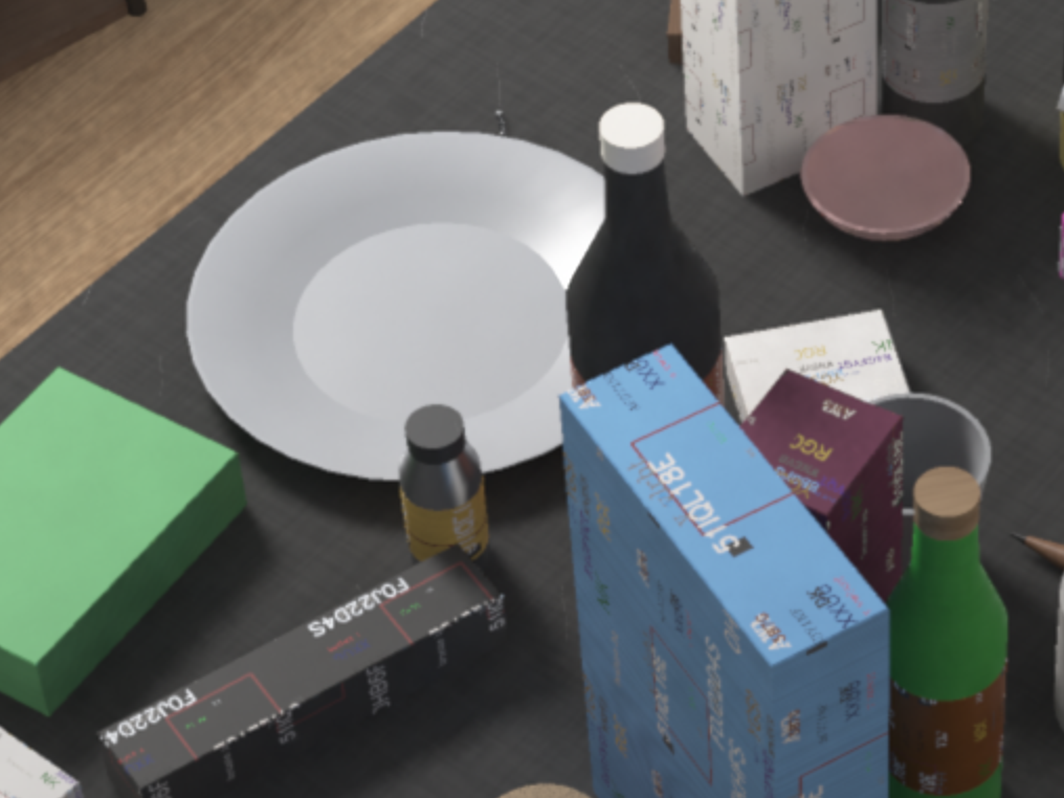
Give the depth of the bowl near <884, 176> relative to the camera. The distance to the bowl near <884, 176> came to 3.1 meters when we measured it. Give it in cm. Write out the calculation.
Distance ≈ 310.0 cm (your figure)
There's nothing to calculate: the depth is 310.0 cm.
